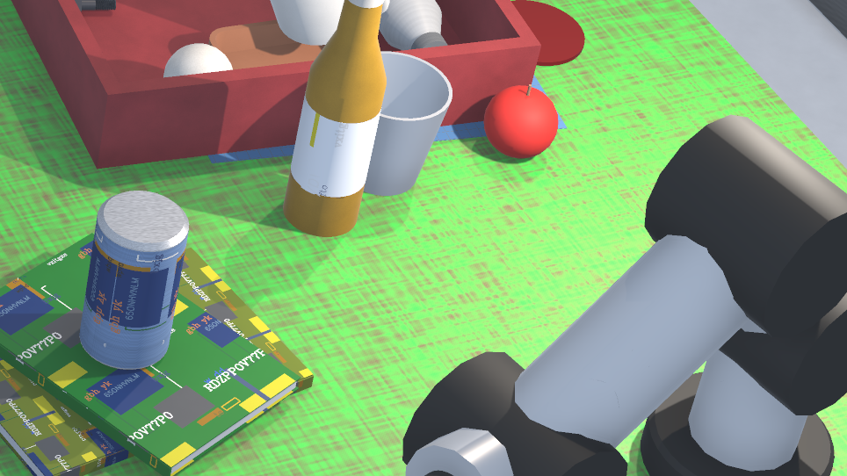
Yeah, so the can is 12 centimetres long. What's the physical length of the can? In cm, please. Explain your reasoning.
Actual size ≈ 12.0 cm (from the question)
There's nothing to calculate: the length is 12.0 cm.
